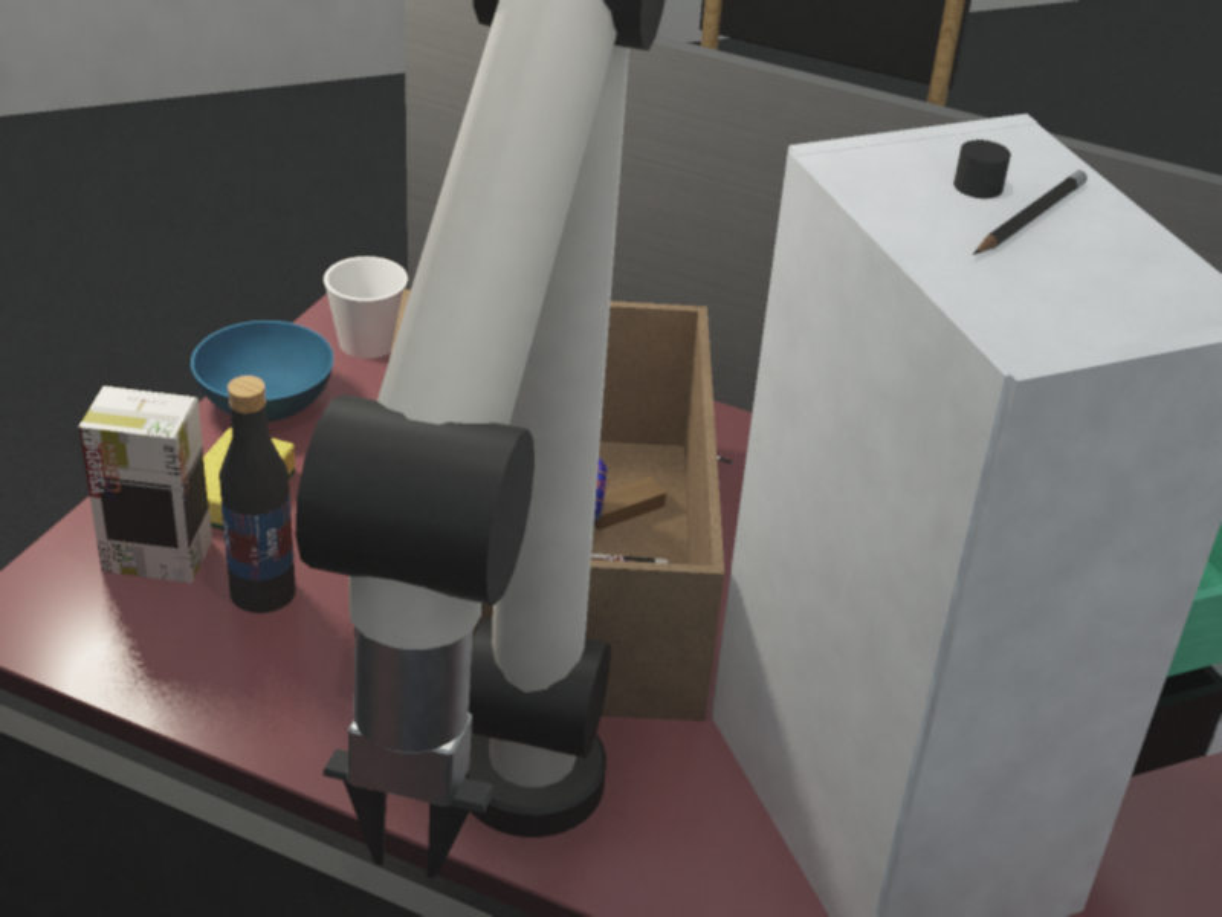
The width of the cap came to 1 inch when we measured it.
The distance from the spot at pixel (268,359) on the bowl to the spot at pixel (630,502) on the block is 14.6 inches.
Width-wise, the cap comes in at 1 inch.
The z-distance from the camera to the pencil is 36.5 inches.
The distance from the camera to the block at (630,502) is 56 inches.
